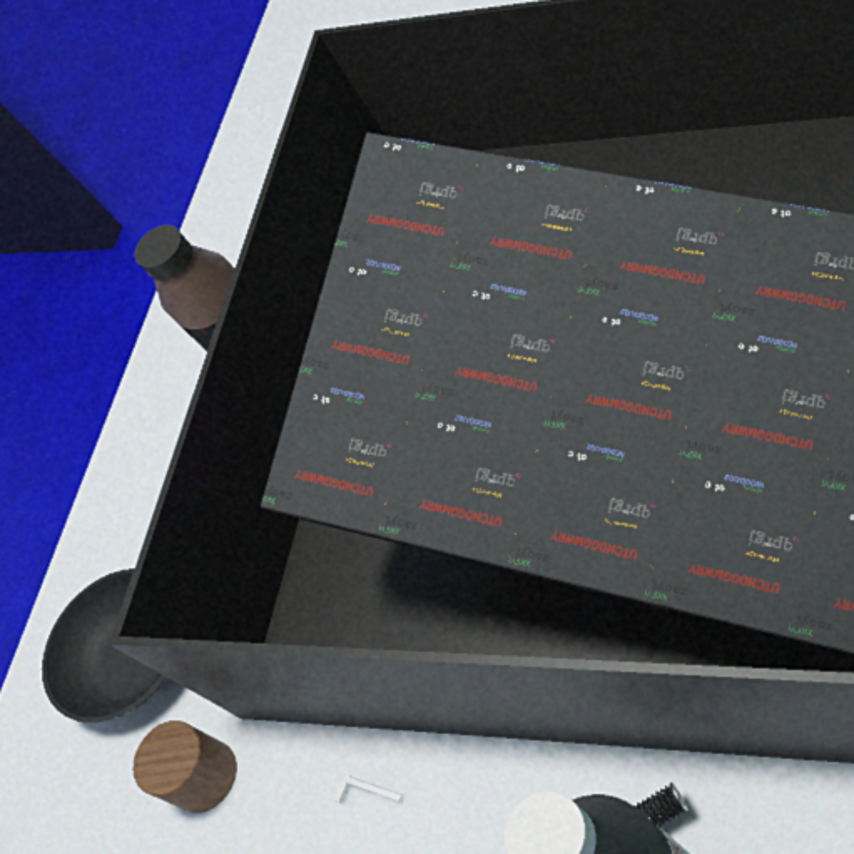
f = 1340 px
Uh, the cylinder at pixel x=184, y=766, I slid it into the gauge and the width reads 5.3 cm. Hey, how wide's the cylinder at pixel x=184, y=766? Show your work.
Real size: about 5.3 cm (given)
Answer: 5.3 cm
